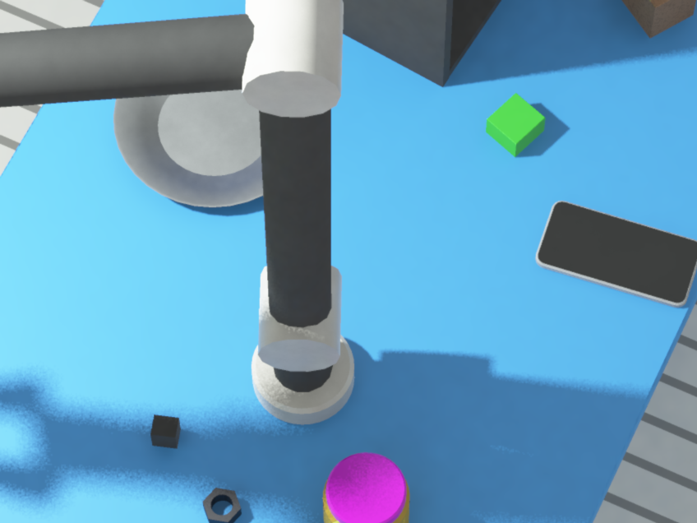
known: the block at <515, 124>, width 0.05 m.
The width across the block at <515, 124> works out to 0.05 m.
